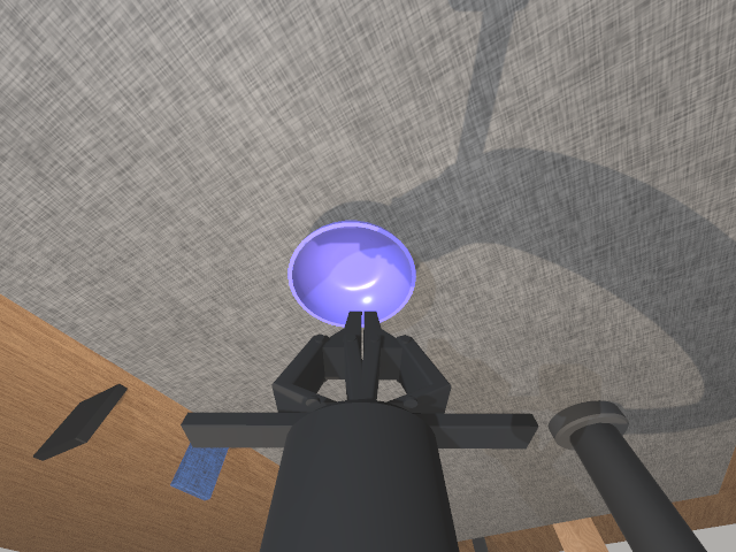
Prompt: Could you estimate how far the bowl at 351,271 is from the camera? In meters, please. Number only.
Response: 0.24

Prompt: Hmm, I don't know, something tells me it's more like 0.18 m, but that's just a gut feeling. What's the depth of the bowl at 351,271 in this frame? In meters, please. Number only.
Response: 0.24

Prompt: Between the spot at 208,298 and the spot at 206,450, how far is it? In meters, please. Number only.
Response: 1.49

